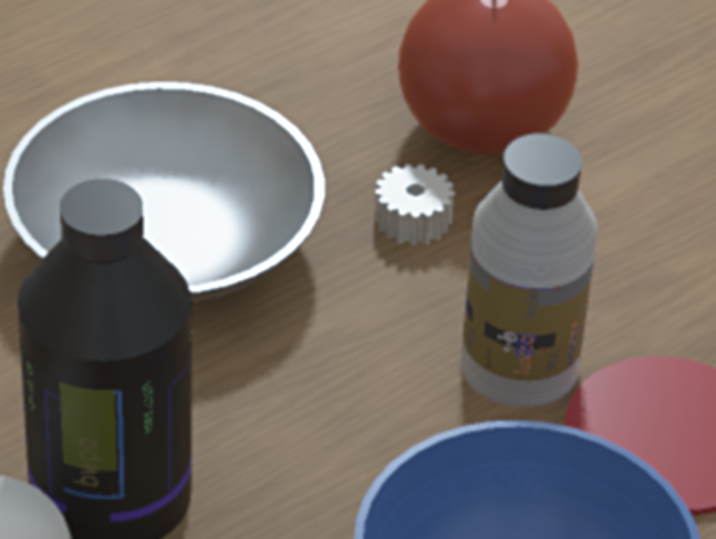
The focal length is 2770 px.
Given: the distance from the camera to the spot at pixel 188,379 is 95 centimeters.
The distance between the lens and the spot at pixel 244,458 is 101.4 centimeters.
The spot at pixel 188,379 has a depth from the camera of 95 centimeters.
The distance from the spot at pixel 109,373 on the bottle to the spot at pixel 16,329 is 15 centimeters.
